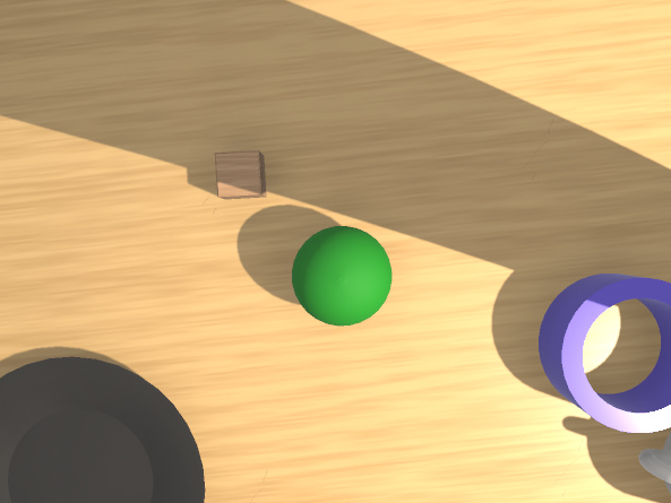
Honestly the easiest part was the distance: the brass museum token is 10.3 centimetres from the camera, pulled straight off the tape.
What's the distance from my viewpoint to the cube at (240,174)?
~41.8 centimetres
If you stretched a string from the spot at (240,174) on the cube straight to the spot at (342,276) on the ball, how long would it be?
~10.4 centimetres
